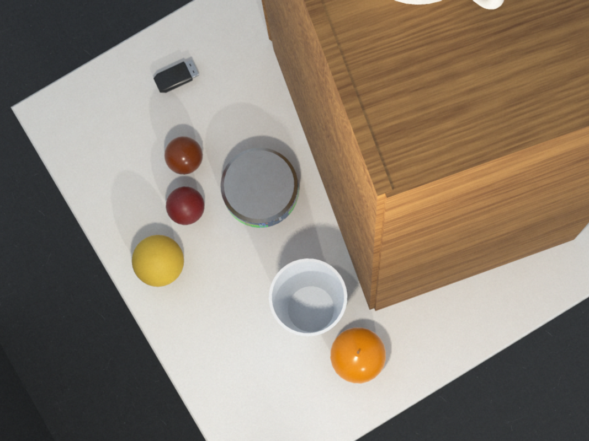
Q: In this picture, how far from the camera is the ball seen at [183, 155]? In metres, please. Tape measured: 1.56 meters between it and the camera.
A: Depth: 1.56 meters.
